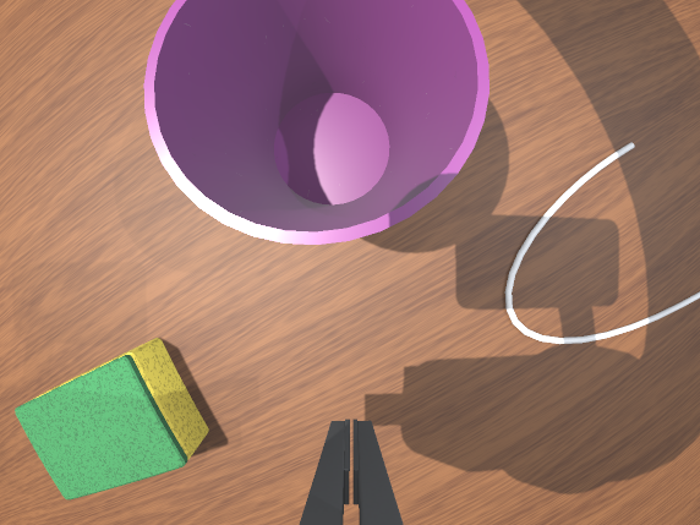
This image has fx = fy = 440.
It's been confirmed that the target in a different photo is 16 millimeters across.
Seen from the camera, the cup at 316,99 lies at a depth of 199 millimeters.
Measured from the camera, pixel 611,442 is 214 millimeters away.
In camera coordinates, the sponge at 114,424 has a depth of 173 millimeters.
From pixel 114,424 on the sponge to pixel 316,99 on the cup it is 182 millimeters.
